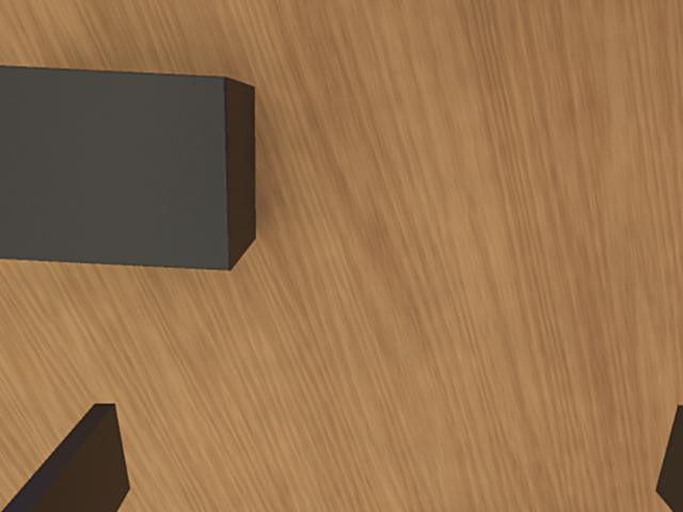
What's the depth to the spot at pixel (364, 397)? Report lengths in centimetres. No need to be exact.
26
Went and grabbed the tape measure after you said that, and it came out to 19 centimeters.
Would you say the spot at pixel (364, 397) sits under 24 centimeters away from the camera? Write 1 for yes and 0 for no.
1
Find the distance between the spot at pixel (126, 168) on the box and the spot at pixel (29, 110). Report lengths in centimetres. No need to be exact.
3
